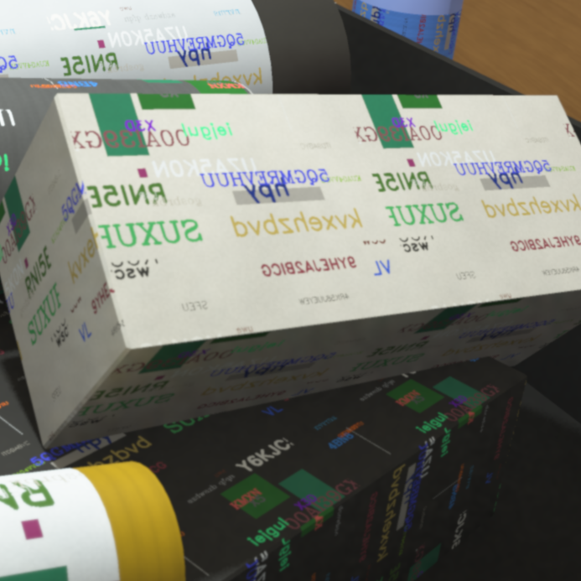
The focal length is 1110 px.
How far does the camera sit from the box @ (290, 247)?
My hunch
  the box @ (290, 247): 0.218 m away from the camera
0.293 m.
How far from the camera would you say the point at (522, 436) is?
0.45 m.
